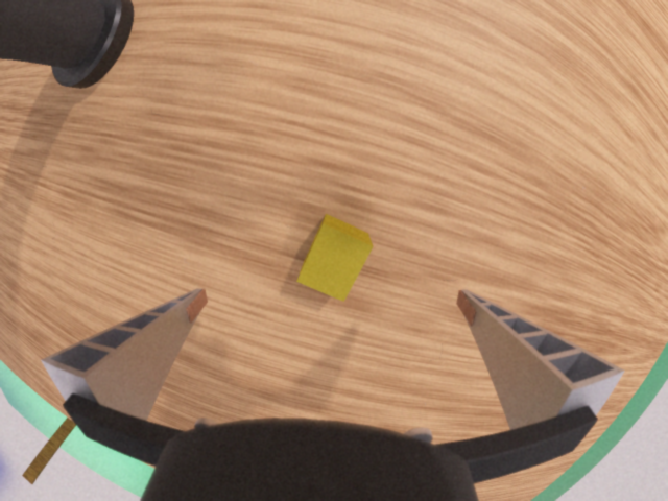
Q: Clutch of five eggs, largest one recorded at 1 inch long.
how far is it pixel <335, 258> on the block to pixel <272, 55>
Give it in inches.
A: 5.2 inches.
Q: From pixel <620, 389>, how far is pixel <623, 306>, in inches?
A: 7.6 inches.
